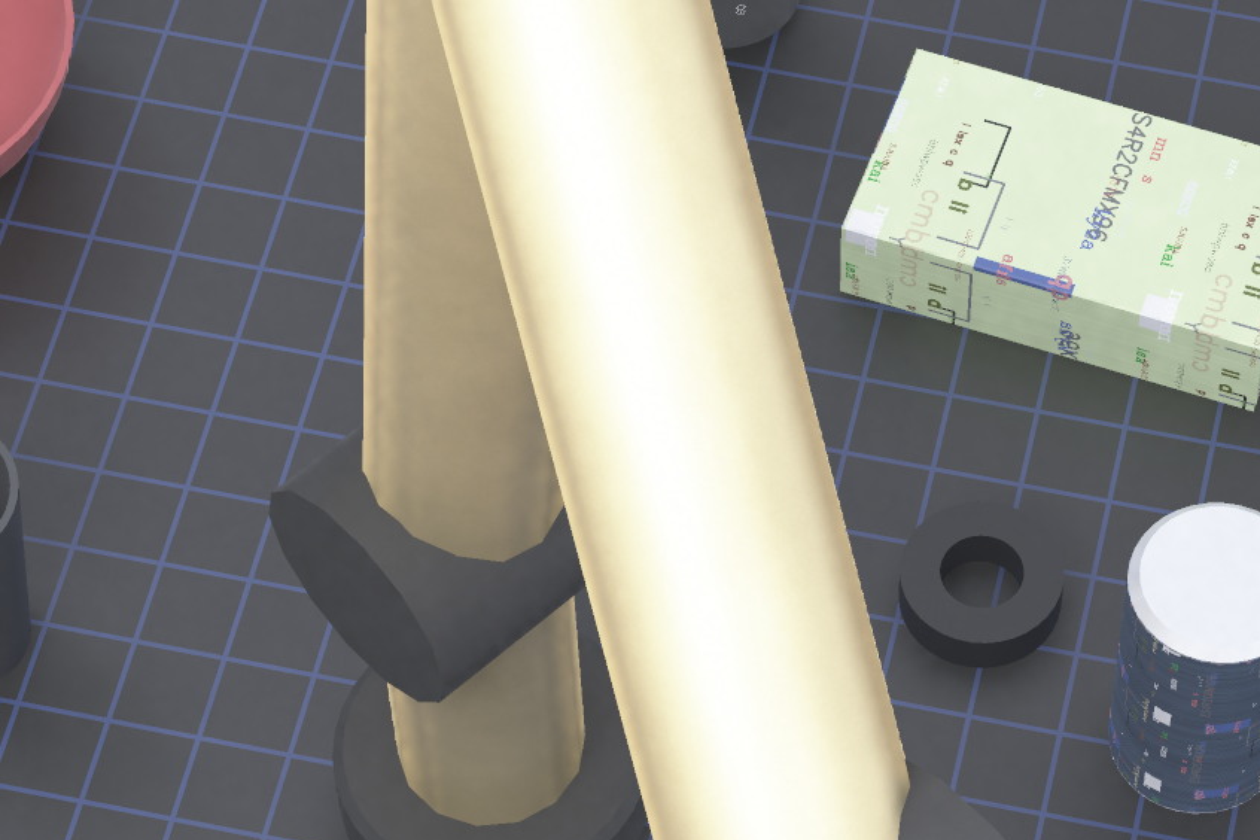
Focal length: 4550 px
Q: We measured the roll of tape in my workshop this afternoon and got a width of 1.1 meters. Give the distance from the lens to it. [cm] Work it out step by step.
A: 1.1 meters can't be right, so I'll go by the picture.
Real size ≈ 6.2 cm
Opposite edges: (900, 585), (1062, 585)
Size in the image = 1062 - 900 = 162 px
Distance from the camera = focal length * real size / size in the image = 4550 * 6.2 / 162 = 174.1 cm
